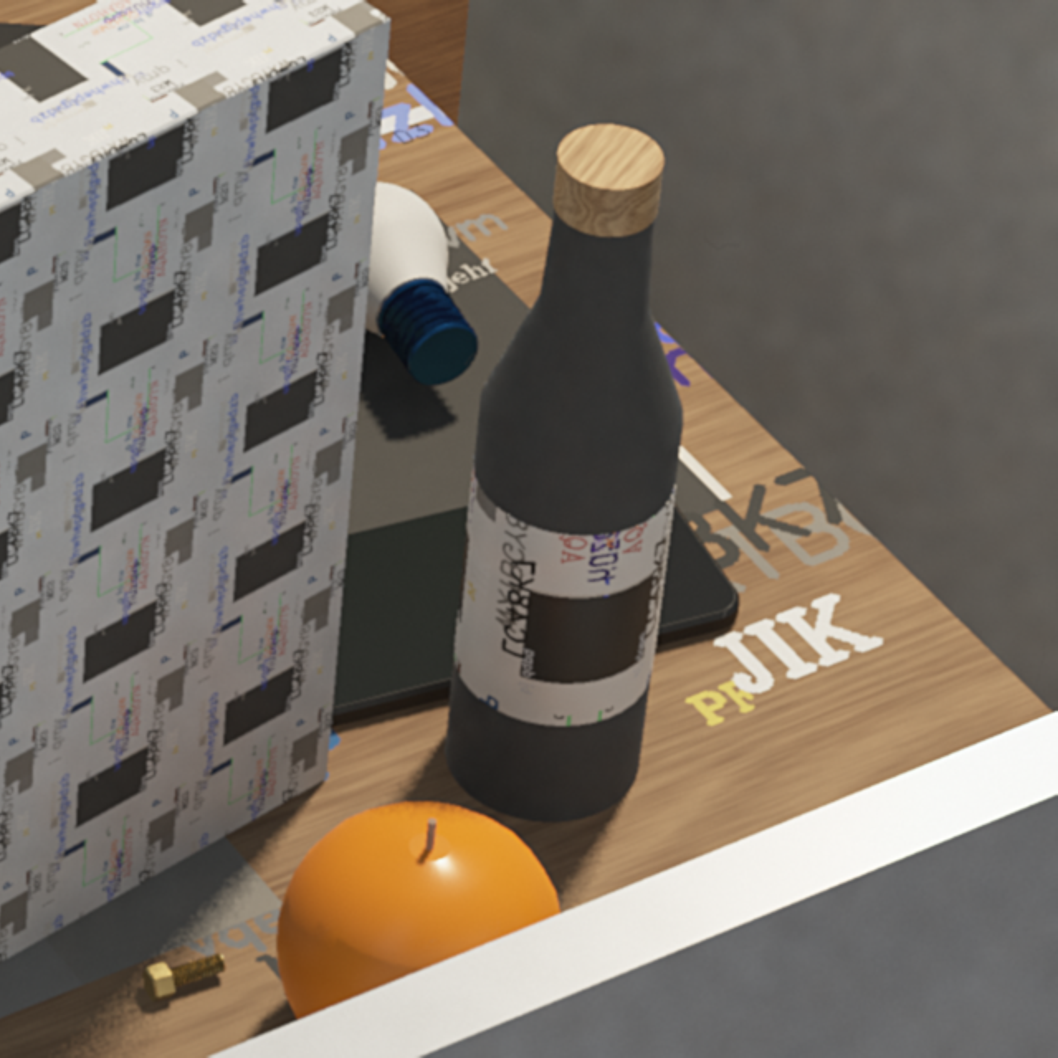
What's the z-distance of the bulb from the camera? 2.03 m
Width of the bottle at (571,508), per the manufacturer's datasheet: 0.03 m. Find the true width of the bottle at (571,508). 0.03 m
